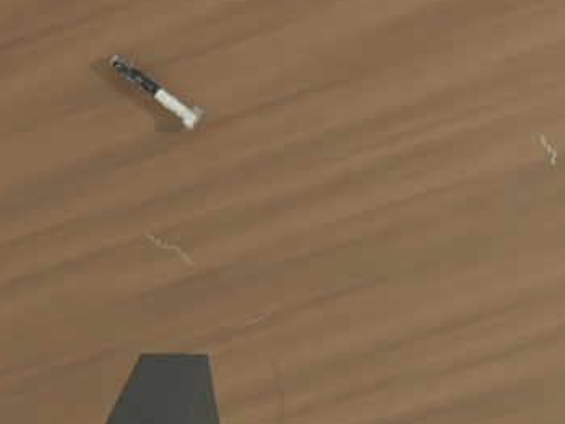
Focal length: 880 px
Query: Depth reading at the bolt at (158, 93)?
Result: 19.1 cm
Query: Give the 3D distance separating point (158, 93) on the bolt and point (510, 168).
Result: 7.8 cm
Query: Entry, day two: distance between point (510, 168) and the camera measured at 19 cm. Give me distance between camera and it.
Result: 19 cm
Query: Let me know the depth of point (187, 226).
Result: 19.9 cm
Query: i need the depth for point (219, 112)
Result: 19.3 cm
